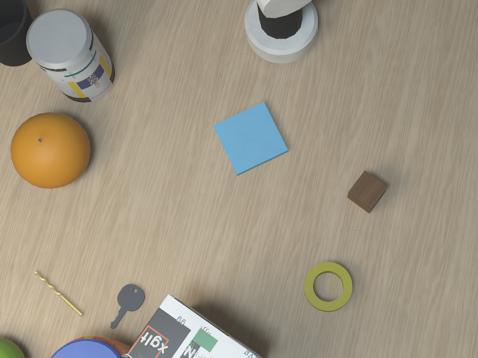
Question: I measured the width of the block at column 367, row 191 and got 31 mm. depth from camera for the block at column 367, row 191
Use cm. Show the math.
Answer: Real size = 3.1 cm (your figure)
Edges: (355, 182), (378, 200)
Apparent size = √((378 − 355)² + (200 − 182)²) = 29 px
Focal length ≈ 890 px
Depth = focal length × real size / apparent size = 890 × 3.1 / 29 = 95.1 cm
